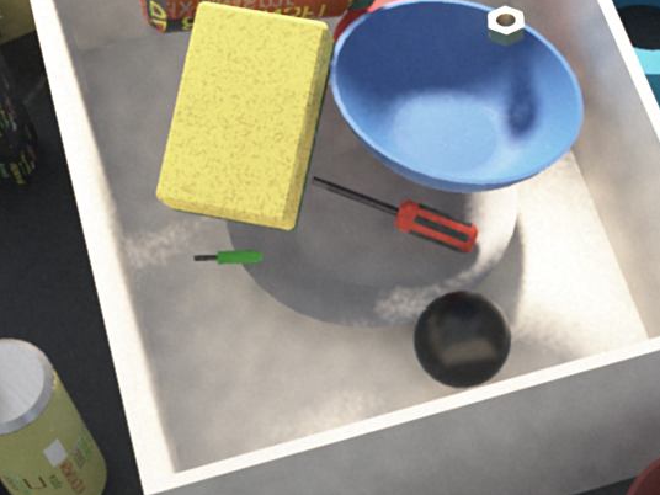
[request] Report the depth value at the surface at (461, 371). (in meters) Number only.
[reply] 0.86
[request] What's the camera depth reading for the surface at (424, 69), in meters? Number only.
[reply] 0.907
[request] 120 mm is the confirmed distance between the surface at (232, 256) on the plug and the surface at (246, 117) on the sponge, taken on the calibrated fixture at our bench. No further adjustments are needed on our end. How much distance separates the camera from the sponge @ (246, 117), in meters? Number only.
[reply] 0.8
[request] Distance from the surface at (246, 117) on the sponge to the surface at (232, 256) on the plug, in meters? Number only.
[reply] 0.12
